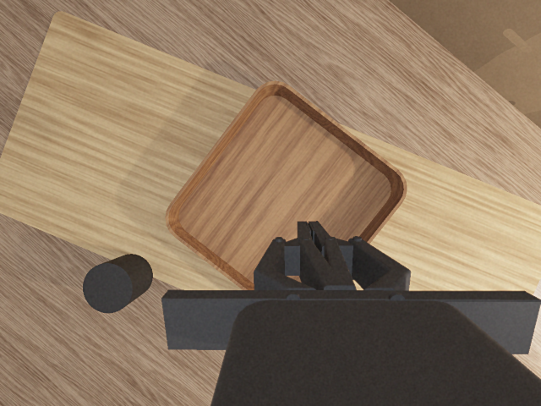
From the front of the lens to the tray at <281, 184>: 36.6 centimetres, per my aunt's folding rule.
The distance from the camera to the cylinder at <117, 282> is 32.4 centimetres.
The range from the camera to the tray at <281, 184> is 36.6 centimetres.
